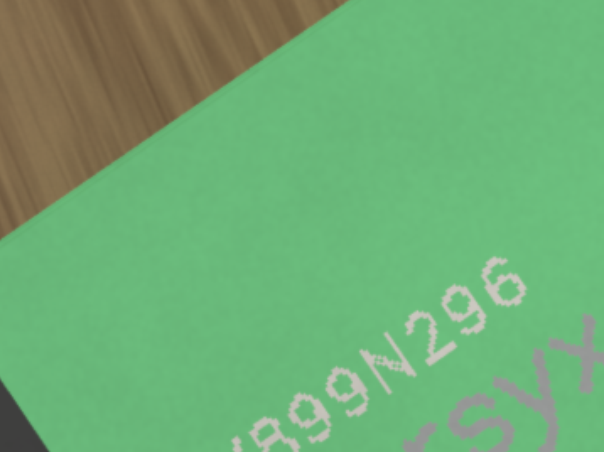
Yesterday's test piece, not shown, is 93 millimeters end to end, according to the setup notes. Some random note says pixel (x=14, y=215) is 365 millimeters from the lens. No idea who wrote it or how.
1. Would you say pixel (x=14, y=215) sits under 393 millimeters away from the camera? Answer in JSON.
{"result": false}
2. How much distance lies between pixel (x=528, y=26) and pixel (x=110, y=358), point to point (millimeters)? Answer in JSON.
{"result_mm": 44}
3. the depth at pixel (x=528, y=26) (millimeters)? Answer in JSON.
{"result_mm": 202}
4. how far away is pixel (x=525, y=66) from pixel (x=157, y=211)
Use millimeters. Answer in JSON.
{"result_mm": 32}
